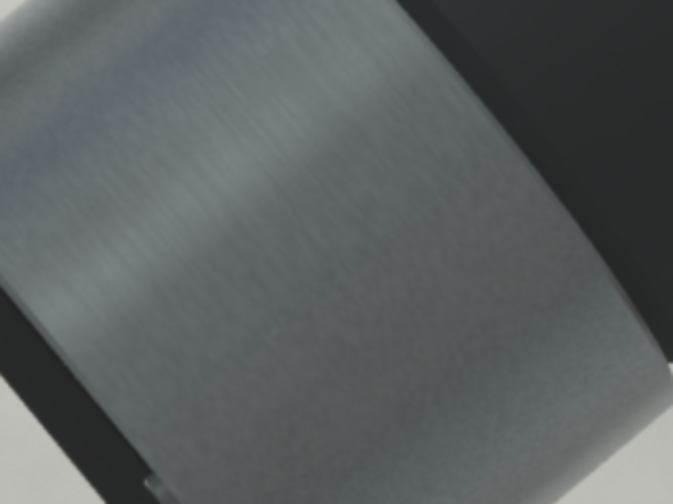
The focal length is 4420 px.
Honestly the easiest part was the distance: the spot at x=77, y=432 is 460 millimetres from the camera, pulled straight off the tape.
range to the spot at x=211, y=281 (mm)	431
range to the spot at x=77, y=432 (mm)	460
